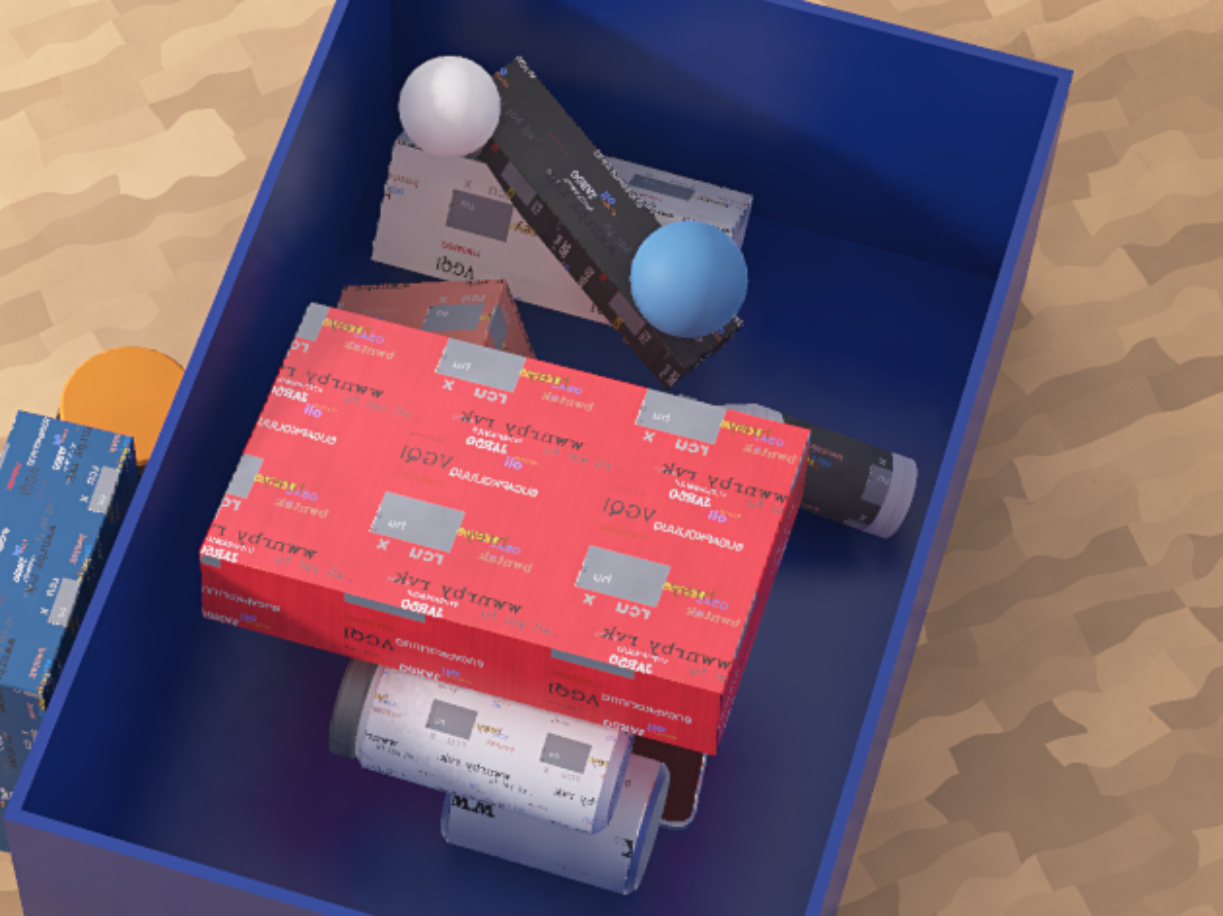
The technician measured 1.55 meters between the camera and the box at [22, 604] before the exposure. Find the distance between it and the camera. That's 1.55 meters.
